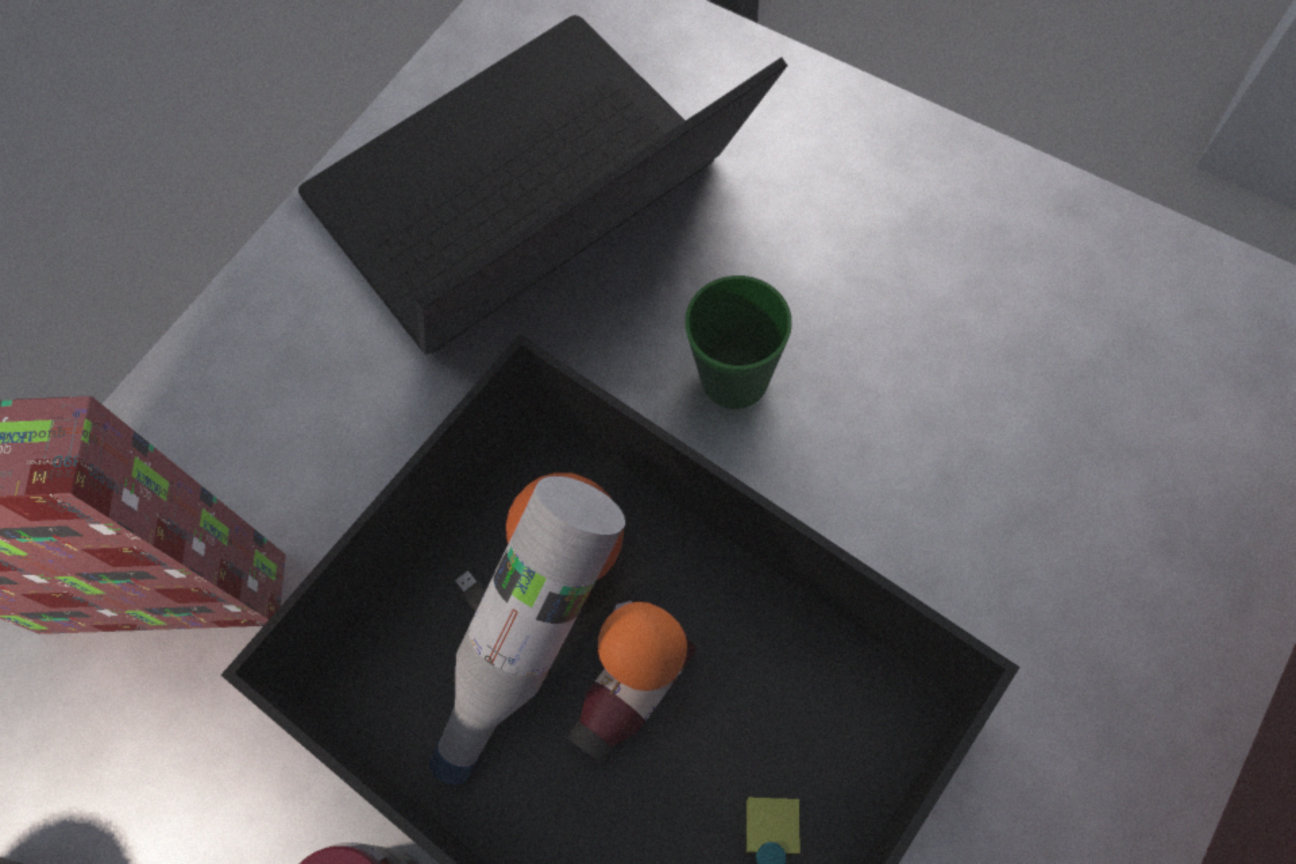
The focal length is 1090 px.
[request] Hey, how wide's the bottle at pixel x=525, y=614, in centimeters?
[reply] The bottle at pixel x=525, y=614: about 5.8 centimeters.
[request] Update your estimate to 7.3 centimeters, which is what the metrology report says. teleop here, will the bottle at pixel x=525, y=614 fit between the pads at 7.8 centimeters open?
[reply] Yes
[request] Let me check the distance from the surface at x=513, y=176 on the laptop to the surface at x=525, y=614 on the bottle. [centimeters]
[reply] Straight line: 56.5 centimeters.
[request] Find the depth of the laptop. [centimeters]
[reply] That's 122 centimeters.
